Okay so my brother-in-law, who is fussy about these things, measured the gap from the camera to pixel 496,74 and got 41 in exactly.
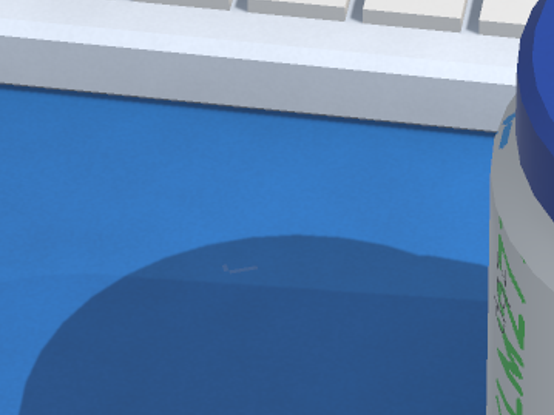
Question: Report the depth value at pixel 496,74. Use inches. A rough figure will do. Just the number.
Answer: 41

